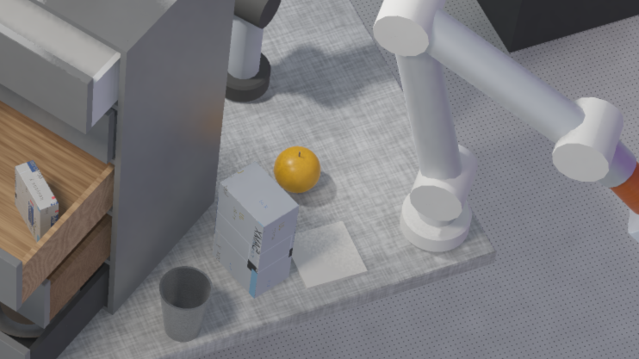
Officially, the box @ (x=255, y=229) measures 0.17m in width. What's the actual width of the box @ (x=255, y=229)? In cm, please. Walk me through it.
True size = 17.0 cm, as given
So the width is 17.0 cm.
